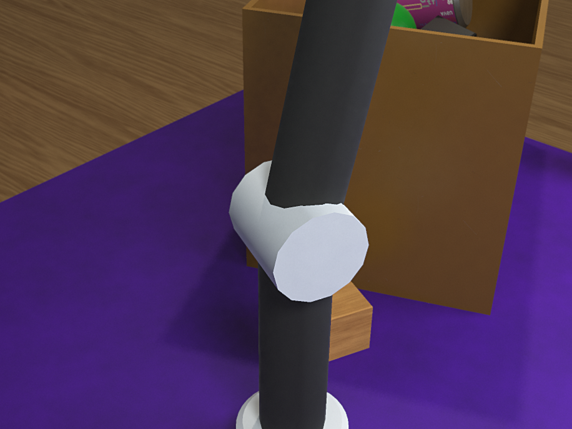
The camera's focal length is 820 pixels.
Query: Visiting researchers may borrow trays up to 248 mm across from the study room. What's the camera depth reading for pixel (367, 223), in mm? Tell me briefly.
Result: Approximately 620 mm.
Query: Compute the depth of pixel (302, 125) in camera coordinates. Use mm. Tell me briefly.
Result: The depth is 374 mm.
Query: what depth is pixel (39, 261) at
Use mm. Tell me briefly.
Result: 682 mm.
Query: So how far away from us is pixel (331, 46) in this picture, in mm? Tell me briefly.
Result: I'd estimate 354 mm.
